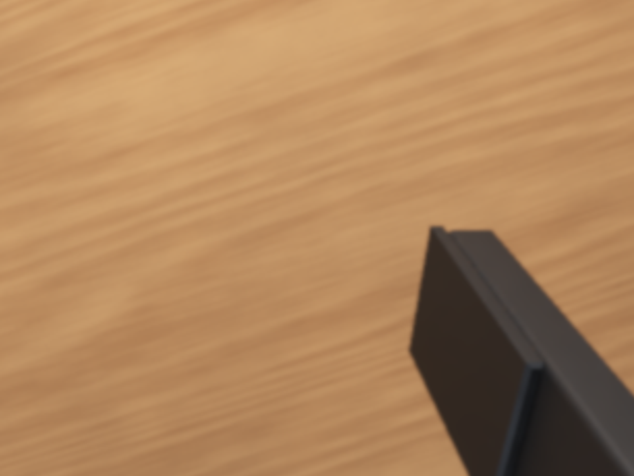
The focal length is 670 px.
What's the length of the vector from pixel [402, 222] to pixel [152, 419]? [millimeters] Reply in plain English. Straight line: 99 mm.
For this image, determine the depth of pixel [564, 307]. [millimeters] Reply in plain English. About 217 mm from the camera.
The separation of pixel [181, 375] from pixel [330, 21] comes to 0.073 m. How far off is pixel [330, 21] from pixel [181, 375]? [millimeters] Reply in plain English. Based on your figure, 73 mm.
